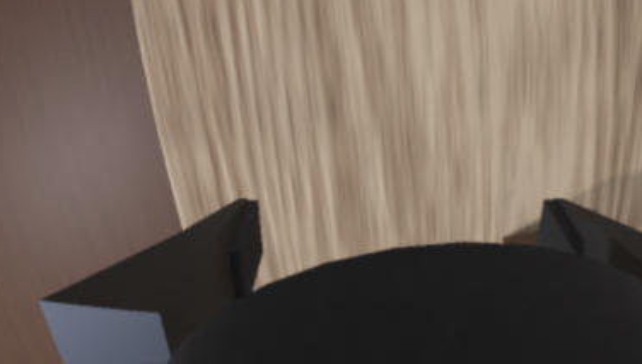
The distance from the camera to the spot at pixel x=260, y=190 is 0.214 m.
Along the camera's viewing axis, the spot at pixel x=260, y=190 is 0.214 m out.
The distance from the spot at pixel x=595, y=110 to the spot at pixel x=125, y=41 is 0.897 m.
